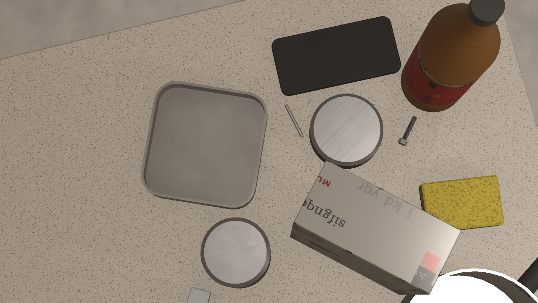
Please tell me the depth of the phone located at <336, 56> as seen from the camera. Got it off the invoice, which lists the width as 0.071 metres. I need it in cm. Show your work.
Physical size ≈ 7.1 cm, as given
Endpoints: (330, 27), (342, 84)
Size in pixels = sqrt((342 - 330)^2 + (84 - 27)^2) = 58 px
Focal length ≈ 950 px
Distance from the camera = focal length * physical size / size in pixels = 950 * 7.1 / 58 = 116.3 cm
